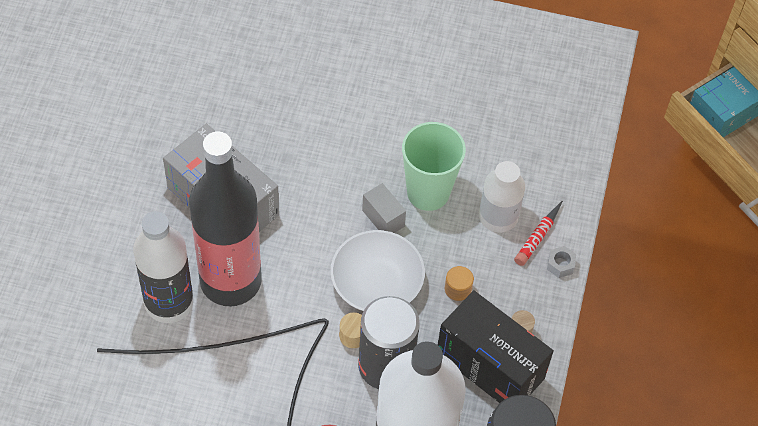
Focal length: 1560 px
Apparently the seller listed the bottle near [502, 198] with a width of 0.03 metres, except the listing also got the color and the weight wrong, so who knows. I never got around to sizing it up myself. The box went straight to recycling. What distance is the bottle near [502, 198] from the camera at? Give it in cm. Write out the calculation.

Real size: about 4.8 cm
Edges: (483, 192), (522, 200)
Size in pixels = sqrt((522 - 483)^2 + (200 - 192)^2) = 40 px
Depth = focal length * real size / size in pixels = 1560 * 4.8 / 40 = 187.2 cm
